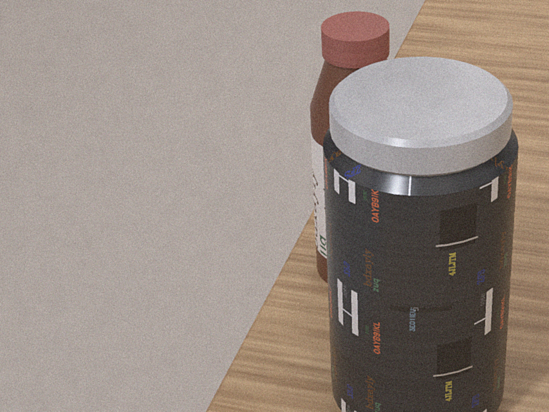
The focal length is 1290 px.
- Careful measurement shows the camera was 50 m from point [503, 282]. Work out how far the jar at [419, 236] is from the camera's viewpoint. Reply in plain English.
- Around 46.8 centimetres.
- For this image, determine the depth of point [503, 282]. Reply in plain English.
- Roughly 50 centimetres. The 50 m figure must have the wrong number or unit.
